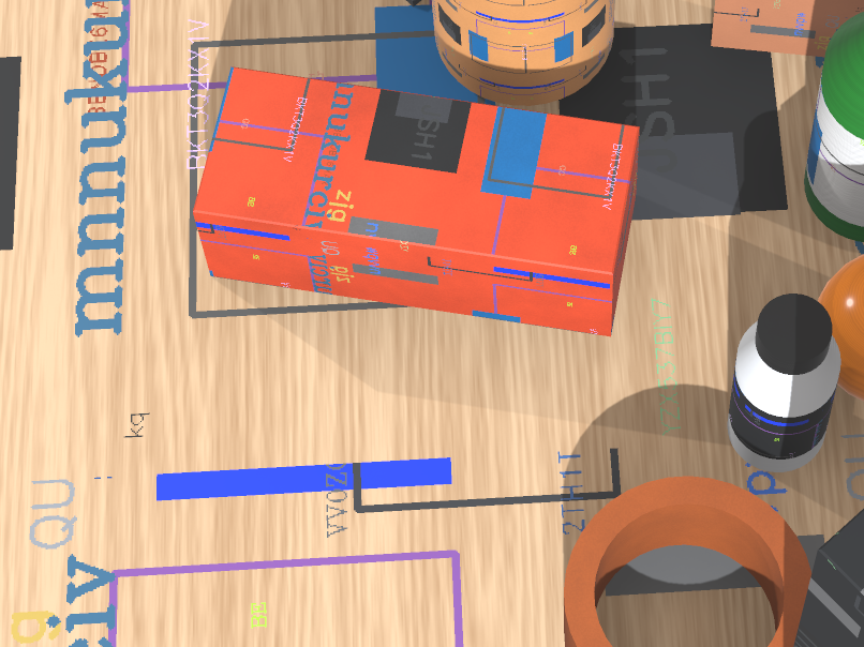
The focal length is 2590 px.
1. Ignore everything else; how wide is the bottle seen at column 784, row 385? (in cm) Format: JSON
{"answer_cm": 4.1}
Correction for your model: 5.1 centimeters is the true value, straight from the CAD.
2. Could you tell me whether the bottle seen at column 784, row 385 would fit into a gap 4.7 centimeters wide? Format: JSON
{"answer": false}
